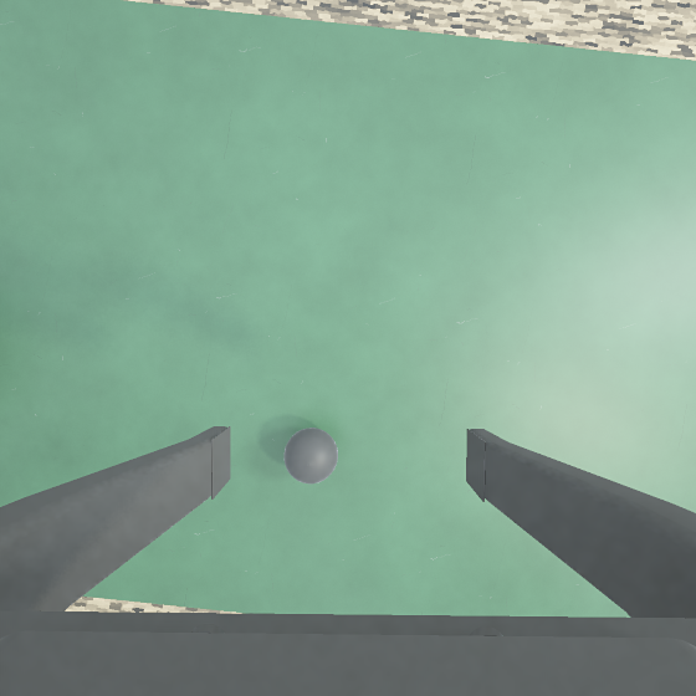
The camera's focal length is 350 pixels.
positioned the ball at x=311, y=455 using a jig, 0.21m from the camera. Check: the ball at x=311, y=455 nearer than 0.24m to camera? Yes
